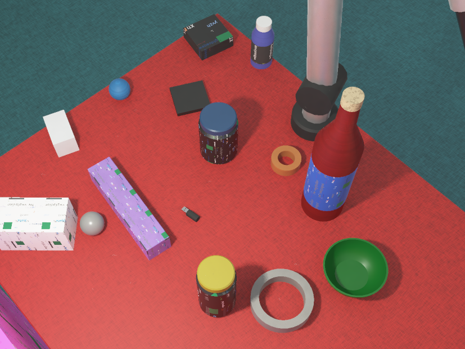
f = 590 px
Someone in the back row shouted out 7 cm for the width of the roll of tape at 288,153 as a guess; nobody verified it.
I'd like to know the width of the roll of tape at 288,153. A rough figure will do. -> Around 5 cm.
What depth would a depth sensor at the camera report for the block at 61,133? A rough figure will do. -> Around 111 cm.
